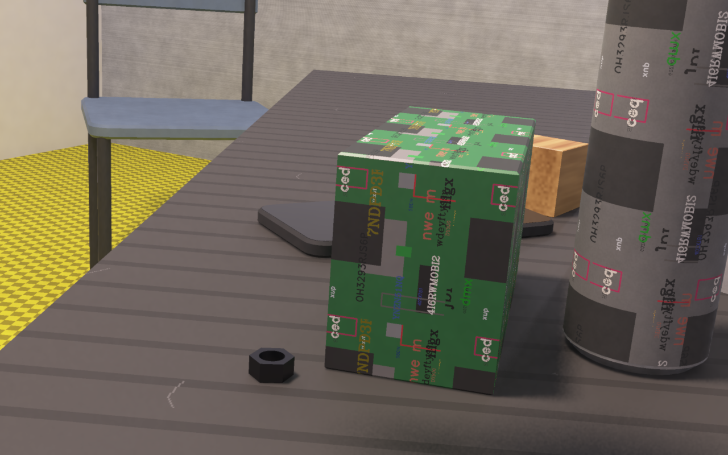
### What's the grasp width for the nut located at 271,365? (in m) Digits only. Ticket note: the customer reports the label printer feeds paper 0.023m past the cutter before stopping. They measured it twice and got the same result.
0.014

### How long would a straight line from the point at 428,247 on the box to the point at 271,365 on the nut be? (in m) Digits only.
0.063

